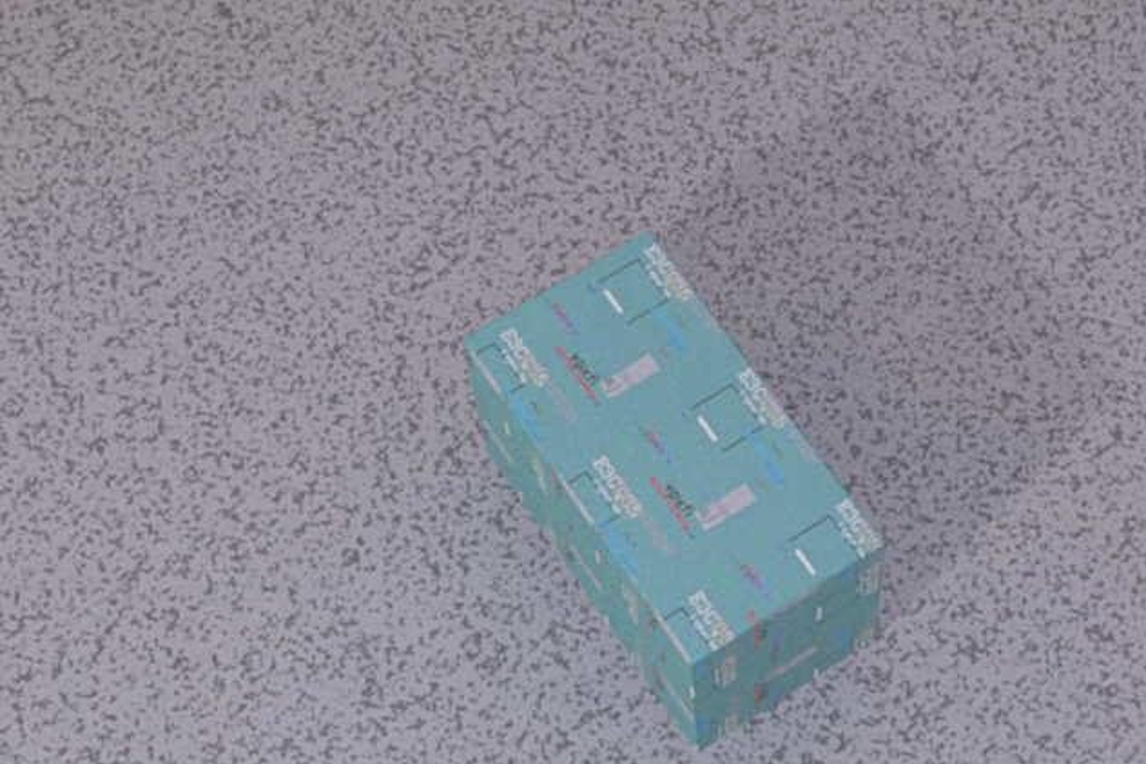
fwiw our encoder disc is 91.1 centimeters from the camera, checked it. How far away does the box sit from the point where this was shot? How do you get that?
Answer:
Real span ≈ 14.5 cm
Opposite edges: (544, 293), (811, 677)
Apparent span = √((811 − 544)² + (677 − 293)²) = 468 px
Focal length ≈ 2700 px
Distance from the camera = focal length × real span ÷ apparent span = 2700 × 14.5 ÷ 468 = 83.7 cm
